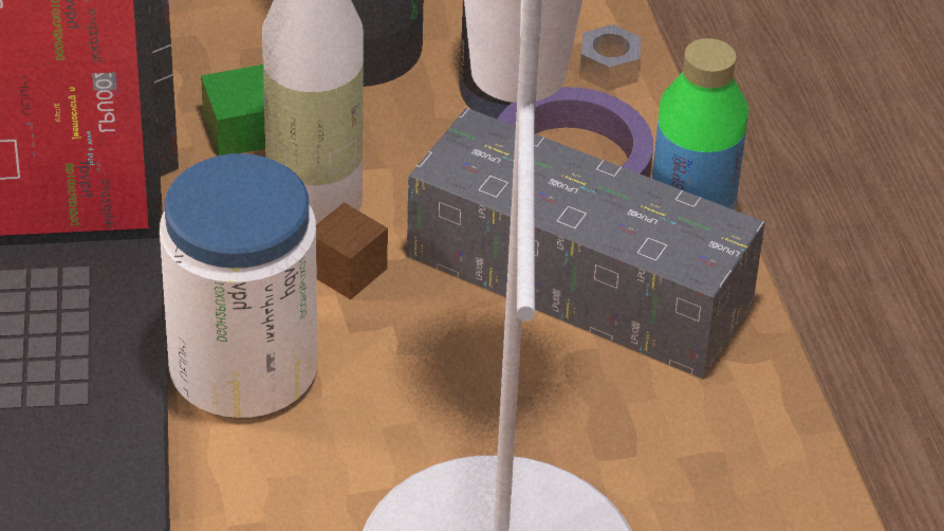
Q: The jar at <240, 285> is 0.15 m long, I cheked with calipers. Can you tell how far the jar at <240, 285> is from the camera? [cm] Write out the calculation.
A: True span ≈ 15.0 cm (as stated)
Edges: (236, 153), (240, 417)
Span in the image = √((240 − 236)² + (417 − 153)²) = 264 px
Focal length ≈ 2530 px
Distance = focal length × true span / span in the image = 2530 × 15.0 / 264 = 143.8 cm
